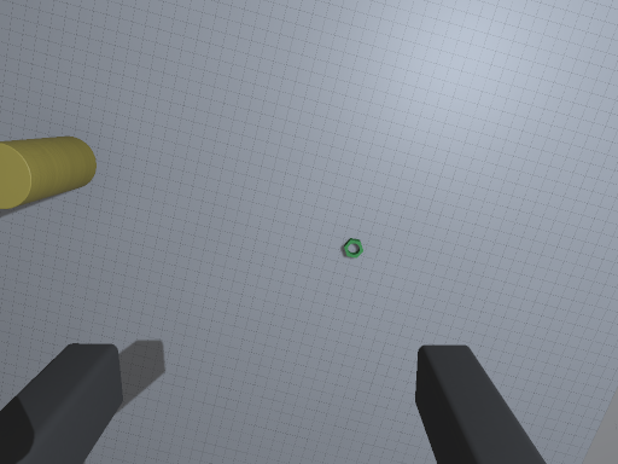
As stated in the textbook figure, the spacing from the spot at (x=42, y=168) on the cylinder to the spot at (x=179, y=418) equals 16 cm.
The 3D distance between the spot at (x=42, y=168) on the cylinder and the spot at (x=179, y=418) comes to 16 cm.
